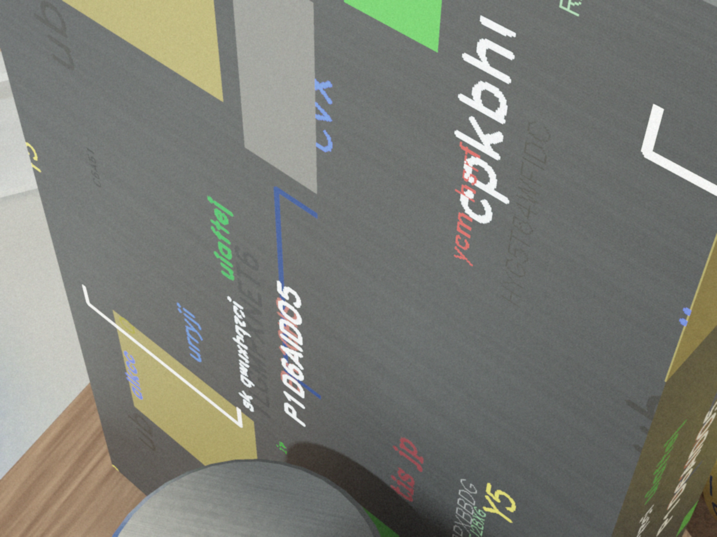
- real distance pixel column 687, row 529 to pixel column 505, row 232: 26.3 cm
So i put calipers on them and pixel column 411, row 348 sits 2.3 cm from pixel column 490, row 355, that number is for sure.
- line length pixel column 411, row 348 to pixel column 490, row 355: 2.3 cm
